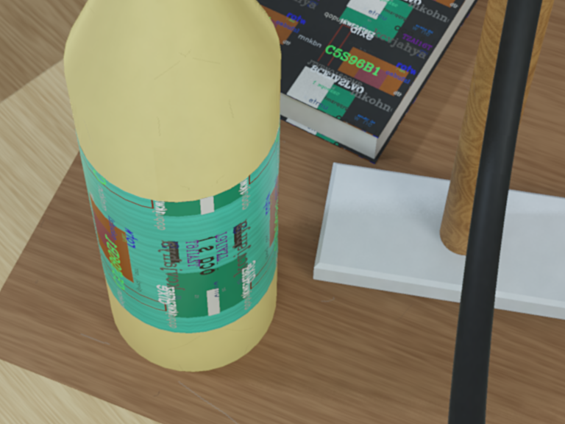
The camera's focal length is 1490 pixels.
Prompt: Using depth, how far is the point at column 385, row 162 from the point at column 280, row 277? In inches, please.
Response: That's roughly 3.2 in.

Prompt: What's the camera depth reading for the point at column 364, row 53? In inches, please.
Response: It's 28.4 in away.

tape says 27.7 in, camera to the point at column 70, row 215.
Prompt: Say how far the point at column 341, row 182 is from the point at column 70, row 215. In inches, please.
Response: It comes to 5.1 in.

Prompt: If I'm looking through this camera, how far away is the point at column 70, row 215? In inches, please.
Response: Depth: 27.7 in.

